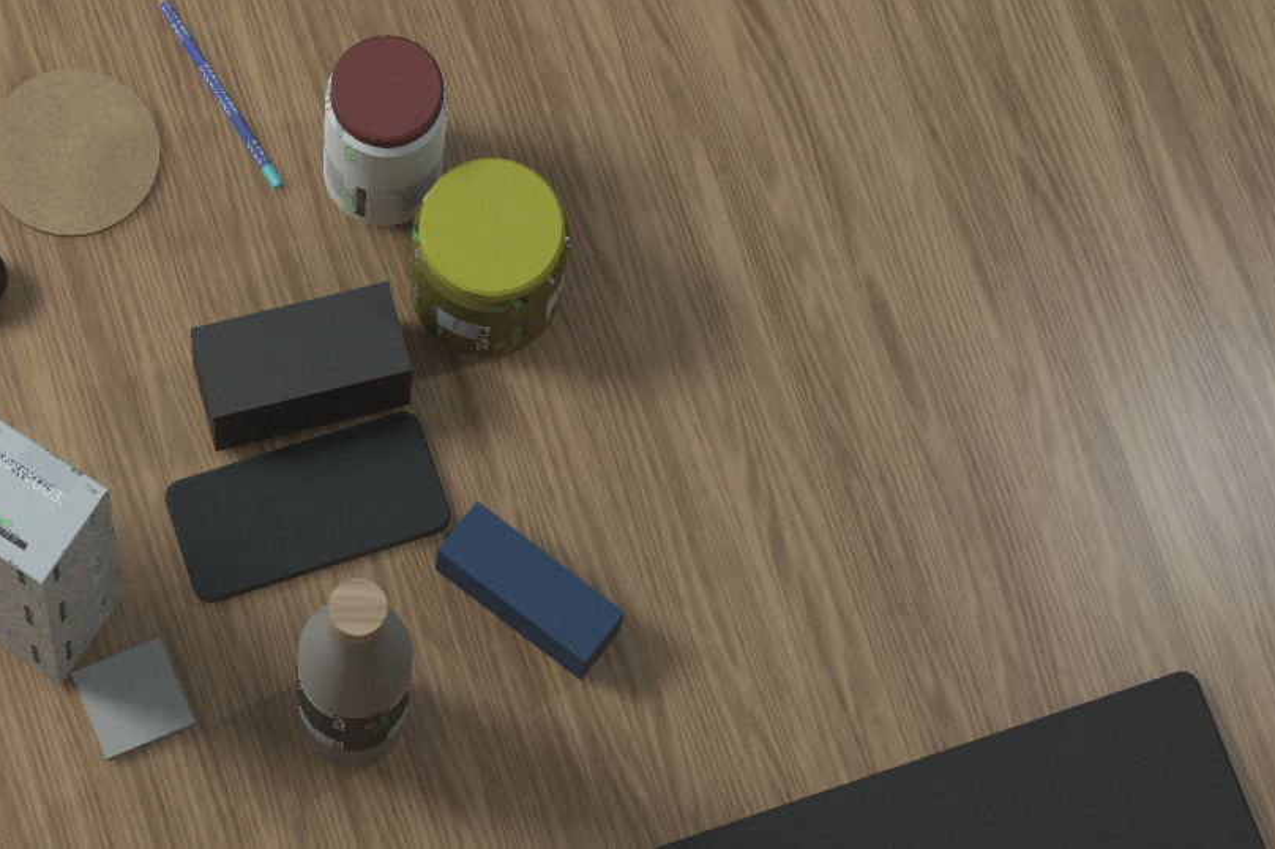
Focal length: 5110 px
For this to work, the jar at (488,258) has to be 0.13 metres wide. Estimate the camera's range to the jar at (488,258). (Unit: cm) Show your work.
Actual size ≈ 8.4 cm
Edge pixels: (412, 244), (564, 269)
Size in the image = √((564 - 412)² + (269 - 244)²) = 154 px
Distance = focal length · actual size / size in the image = 5110 · 8.4 / 154 = 278.7 cm
